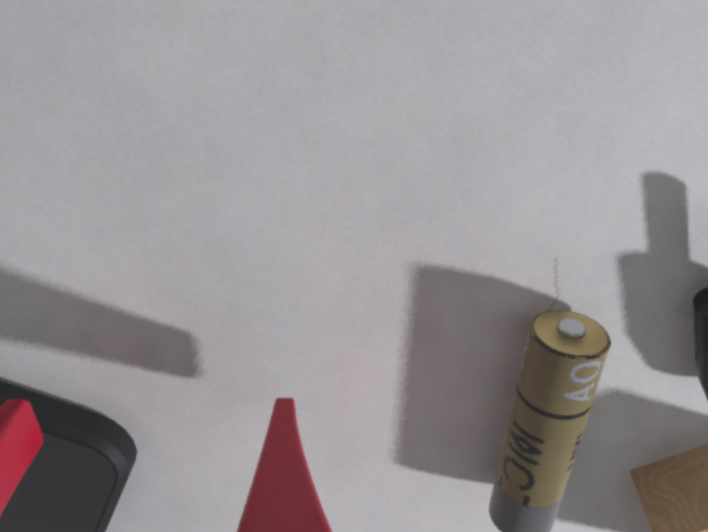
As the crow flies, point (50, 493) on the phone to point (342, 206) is 90 mm.
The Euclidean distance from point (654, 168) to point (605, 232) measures 13 mm.
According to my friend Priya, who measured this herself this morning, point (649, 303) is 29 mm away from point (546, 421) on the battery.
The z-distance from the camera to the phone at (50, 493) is 139 mm.
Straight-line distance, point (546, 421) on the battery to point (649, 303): 29 mm.
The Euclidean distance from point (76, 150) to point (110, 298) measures 28 mm.
